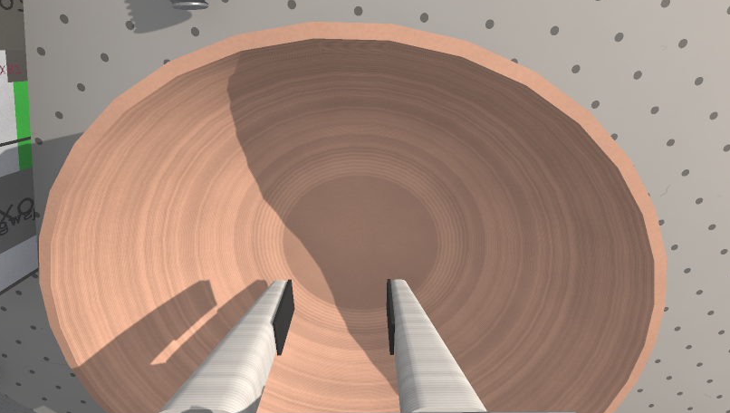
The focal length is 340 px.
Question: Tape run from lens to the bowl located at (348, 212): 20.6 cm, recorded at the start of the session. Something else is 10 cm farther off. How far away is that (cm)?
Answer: 30.6 cm

